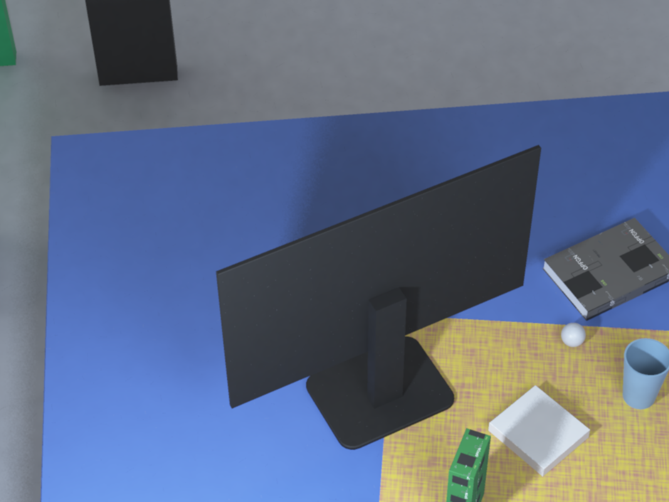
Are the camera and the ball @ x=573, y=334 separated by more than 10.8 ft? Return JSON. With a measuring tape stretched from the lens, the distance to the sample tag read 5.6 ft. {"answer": false}
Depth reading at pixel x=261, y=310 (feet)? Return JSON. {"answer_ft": 7.8}
